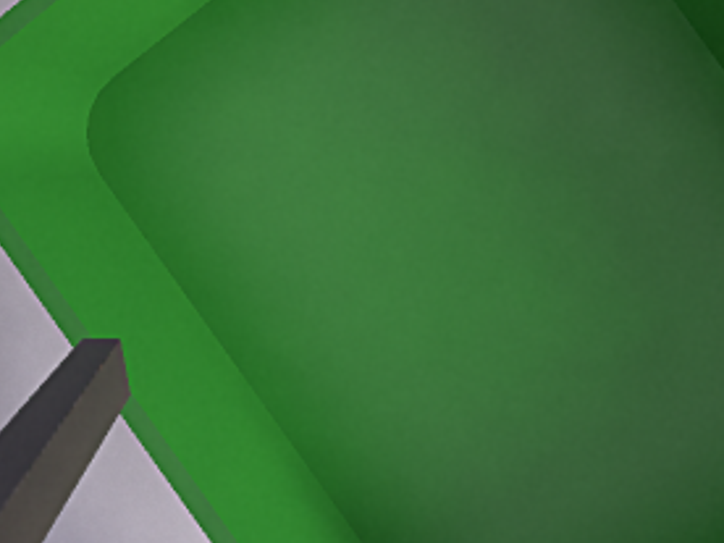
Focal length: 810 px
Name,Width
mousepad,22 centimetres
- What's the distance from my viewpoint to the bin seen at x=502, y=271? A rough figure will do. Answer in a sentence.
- It's 26 centimetres away.
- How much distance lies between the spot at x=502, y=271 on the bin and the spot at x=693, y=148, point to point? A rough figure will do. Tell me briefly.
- Roughly 7 centimetres in a straight line.
